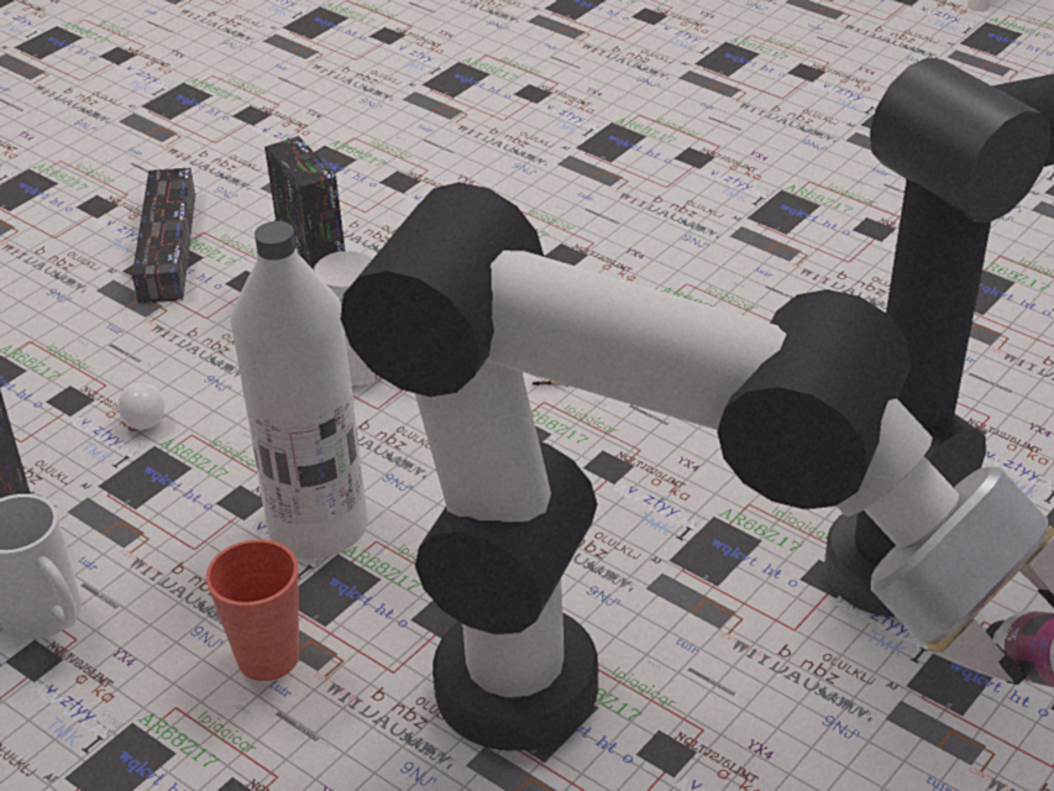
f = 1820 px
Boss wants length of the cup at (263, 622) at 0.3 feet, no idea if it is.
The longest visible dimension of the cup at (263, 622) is 0.4 feet.
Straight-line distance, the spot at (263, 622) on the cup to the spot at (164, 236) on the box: 2 feet.
